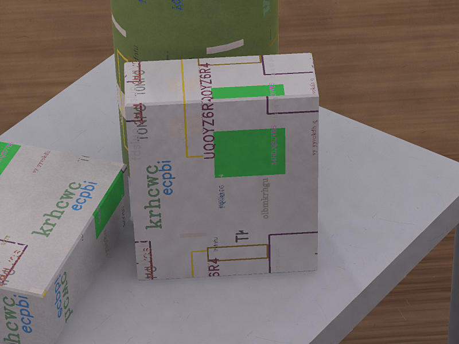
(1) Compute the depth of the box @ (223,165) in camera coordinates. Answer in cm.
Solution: 65.7 centimetres
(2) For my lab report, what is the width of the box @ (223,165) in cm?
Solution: 7 centimetres
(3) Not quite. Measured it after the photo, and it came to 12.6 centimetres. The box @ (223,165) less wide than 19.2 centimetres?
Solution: yep
